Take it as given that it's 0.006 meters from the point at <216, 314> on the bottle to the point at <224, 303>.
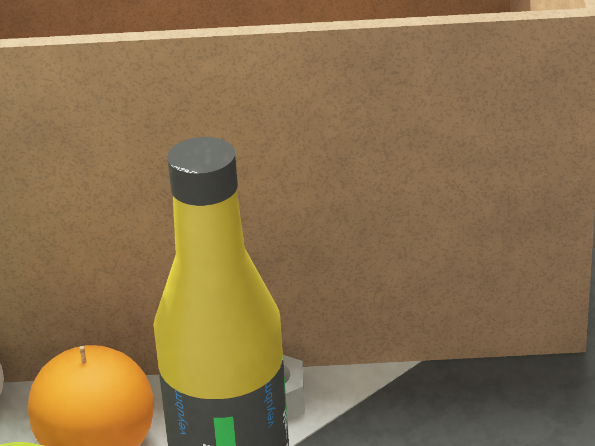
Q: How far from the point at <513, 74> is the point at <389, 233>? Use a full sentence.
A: A straight line from the point at <389, 233> to the point at <513, 74> would be 0.108 meters long.
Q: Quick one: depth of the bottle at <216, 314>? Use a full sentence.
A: Along the camera's viewing axis, the bottle at <216, 314> is 0.714 meters out.
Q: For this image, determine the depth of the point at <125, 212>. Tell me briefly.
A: The scene depth at the point at <125, 212> is 0.852 meters.
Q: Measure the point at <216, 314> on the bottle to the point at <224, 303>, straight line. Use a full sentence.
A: The segment joining the point at <216, 314> on the bottle and the point at <224, 303> has a length of 0.006 meters.
